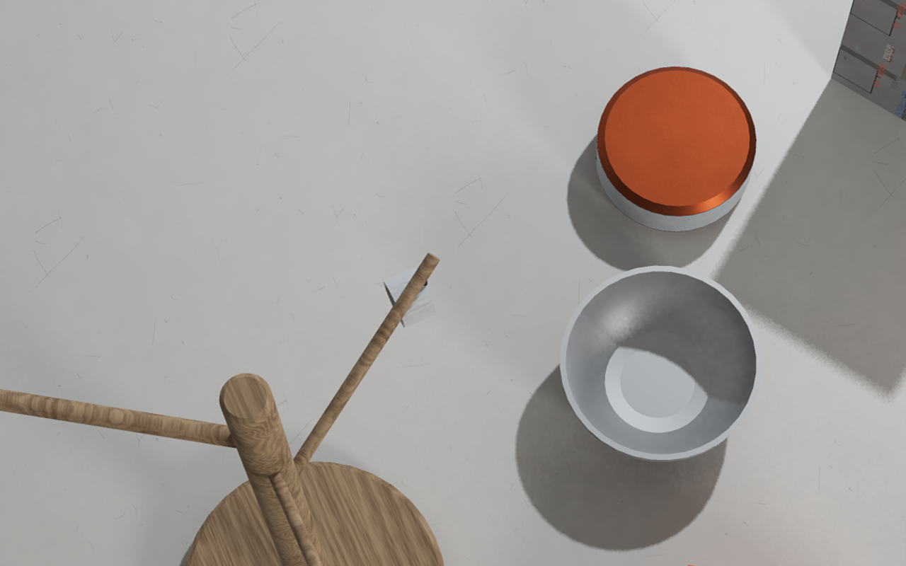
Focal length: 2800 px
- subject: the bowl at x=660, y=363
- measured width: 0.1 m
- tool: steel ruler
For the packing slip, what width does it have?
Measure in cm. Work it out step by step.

Real size = 10.0 cm, as given
So the width is 10.0 cm.
